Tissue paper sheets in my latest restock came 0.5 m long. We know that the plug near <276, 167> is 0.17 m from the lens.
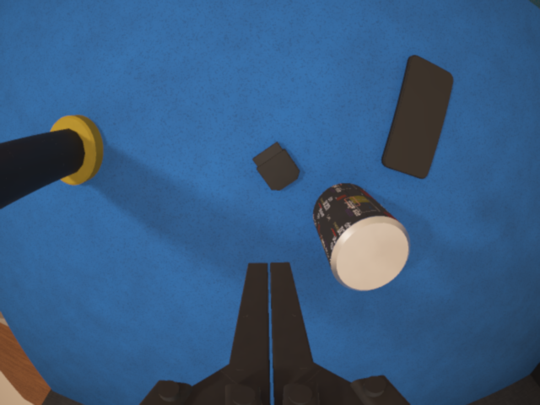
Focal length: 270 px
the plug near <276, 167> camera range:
0.17 m
